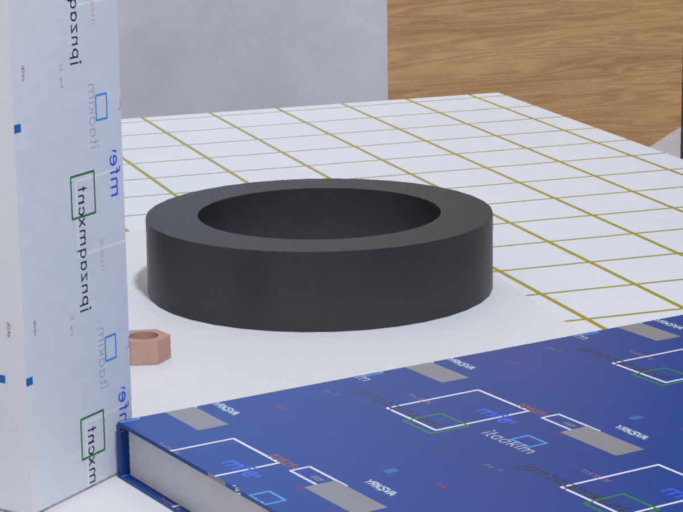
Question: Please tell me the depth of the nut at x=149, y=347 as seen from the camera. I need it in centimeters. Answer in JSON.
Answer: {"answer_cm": 60.8}

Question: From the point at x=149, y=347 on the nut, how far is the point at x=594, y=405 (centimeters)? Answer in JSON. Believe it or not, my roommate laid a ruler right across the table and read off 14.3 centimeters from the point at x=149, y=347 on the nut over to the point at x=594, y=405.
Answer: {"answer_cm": 14.3}

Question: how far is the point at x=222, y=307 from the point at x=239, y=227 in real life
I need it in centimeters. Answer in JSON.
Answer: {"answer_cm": 7.4}

